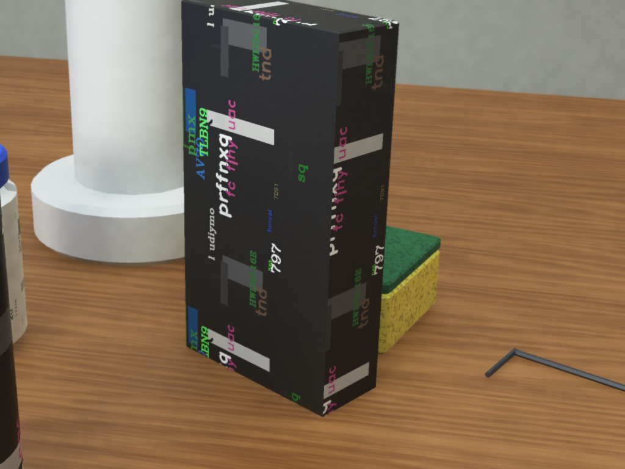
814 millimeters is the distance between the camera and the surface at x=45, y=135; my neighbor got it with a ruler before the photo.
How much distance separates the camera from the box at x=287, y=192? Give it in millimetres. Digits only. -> 423
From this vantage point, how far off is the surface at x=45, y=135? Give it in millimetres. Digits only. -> 814
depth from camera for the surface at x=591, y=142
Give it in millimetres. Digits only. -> 846
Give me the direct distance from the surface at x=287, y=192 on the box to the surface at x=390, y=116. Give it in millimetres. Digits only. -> 52
